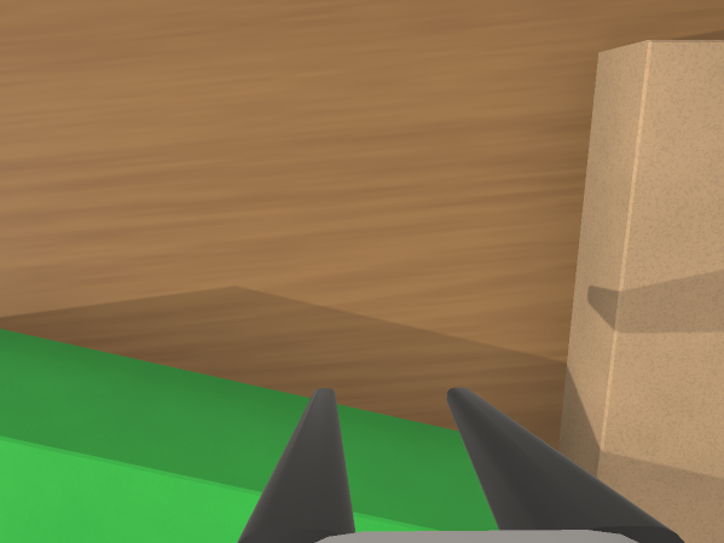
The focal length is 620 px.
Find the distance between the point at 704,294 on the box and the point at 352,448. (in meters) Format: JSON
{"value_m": 0.13}
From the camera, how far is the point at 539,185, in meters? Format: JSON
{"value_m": 0.241}
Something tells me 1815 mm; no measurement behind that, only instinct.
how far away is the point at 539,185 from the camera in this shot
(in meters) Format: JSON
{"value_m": 0.241}
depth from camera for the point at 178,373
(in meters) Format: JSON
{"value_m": 0.241}
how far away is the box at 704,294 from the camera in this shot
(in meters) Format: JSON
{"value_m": 0.218}
